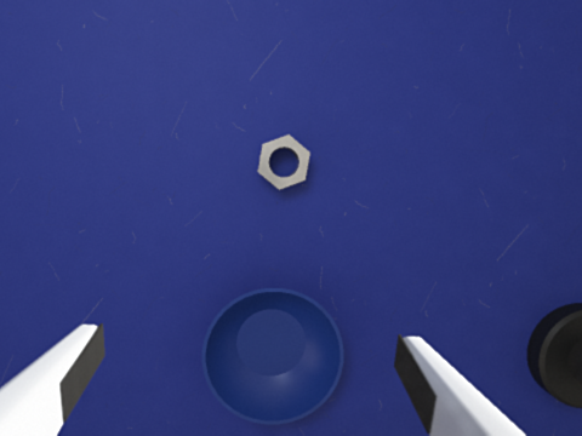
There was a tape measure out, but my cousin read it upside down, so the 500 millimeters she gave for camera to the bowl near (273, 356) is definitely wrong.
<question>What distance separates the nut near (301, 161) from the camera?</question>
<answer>The nut near (301, 161) is at a depth of 356 millimeters.</answer>
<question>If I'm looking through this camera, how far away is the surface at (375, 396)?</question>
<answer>The depth at the surface at (375, 396) is 404 millimeters.</answer>
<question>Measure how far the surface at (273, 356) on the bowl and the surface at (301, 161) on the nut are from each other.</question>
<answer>Taking depth into account, the surface at (273, 356) on the bowl and the surface at (301, 161) on the nut are 171 millimeters apart.</answer>
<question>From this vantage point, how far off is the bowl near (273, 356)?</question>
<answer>In camera coordinates, the bowl near (273, 356) has a depth of 387 millimeters.</answer>
